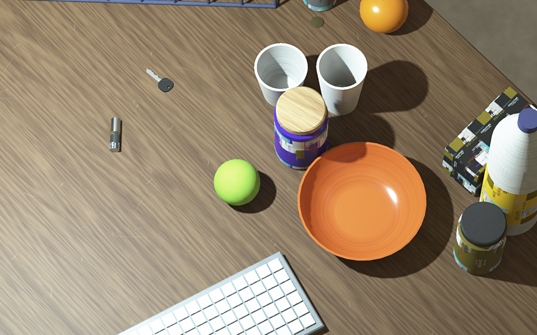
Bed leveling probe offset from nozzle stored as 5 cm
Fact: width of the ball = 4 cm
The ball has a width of 4 cm.
